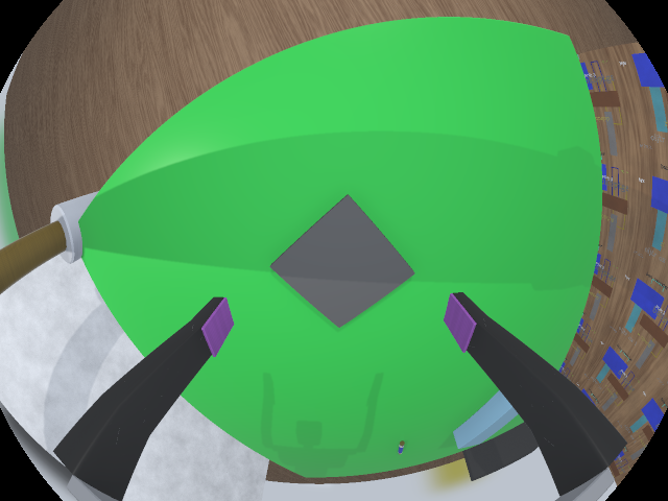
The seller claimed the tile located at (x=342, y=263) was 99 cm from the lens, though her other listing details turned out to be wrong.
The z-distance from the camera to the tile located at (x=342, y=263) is 17 cm.
